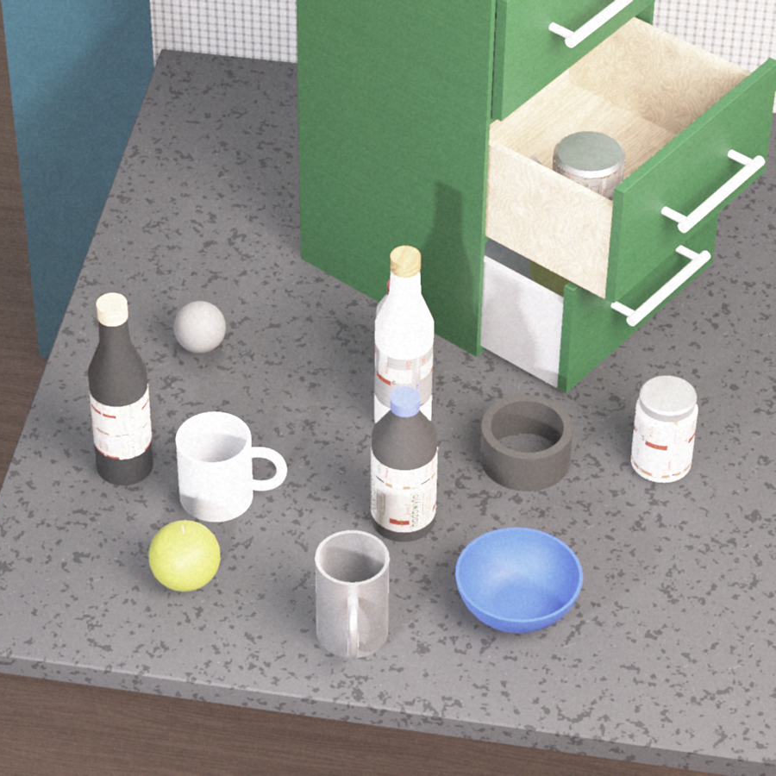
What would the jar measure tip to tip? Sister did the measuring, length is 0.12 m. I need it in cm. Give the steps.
Physical size ≈ 12.0 cm, as given
So the length is 12.0 cm.
